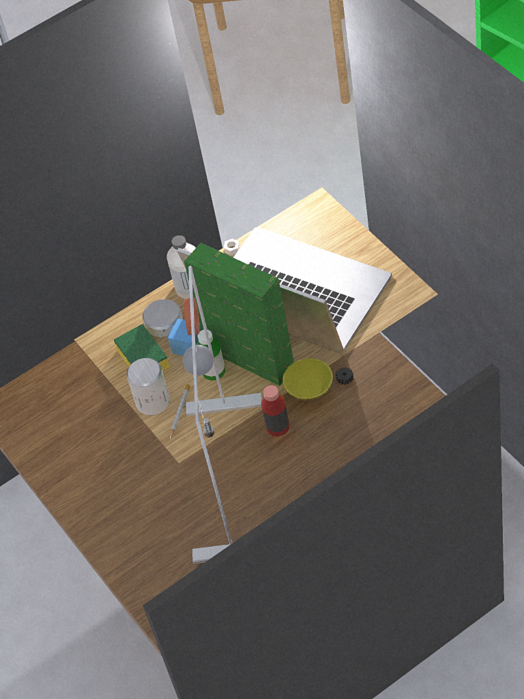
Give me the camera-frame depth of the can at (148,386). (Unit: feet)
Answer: 11
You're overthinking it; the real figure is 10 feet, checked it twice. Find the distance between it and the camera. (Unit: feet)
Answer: 10
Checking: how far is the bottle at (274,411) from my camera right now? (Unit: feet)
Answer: 10
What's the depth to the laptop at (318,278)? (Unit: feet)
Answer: 11
